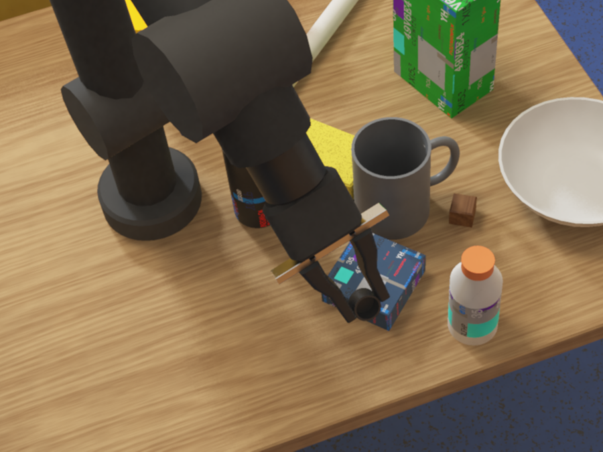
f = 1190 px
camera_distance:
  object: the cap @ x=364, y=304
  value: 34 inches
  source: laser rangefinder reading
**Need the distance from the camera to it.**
34 inches.

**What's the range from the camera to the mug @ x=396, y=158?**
47.3 inches.

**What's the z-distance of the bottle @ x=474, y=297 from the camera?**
41.4 inches.

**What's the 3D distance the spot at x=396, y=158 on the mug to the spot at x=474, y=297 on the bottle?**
8.1 inches.

